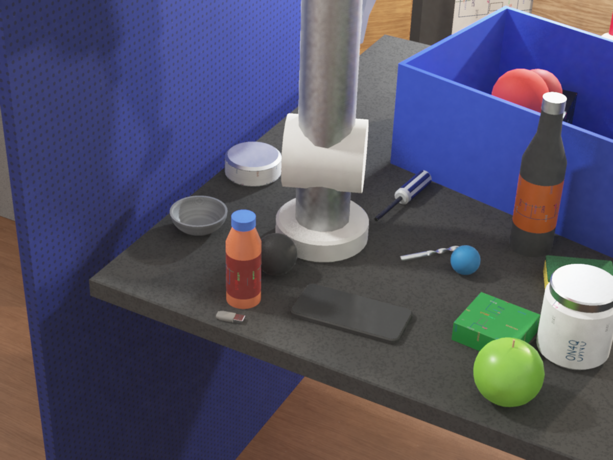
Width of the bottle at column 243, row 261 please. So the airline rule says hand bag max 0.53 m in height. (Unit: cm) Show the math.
Depth ≈ 146.1 cm
Opposite edges: (226, 259), (260, 259)
Apparent span = 260 - 226 = 34 px
Focal length ≈ 1170 px
Actual span = depth · apparent span / focal length = 146.1 · 34 / 1170 = 4.2 cm
